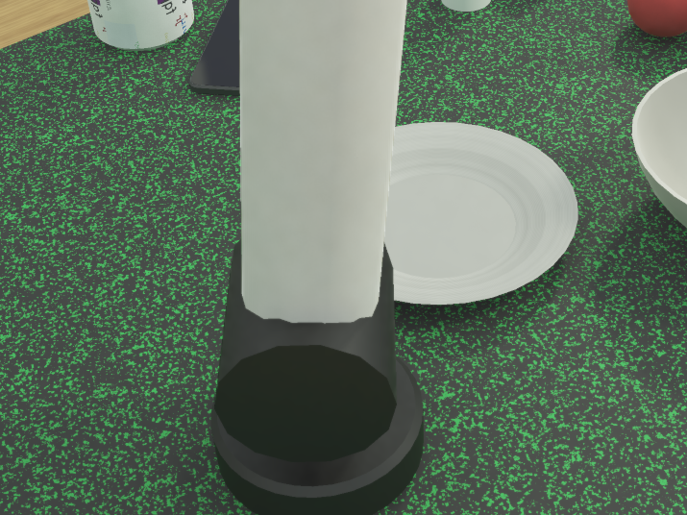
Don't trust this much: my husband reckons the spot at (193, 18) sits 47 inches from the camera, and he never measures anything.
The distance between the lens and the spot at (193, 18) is 39.8 inches.
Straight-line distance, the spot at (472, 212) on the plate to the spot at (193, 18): 13 inches.
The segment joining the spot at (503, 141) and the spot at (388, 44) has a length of 14.9 inches.
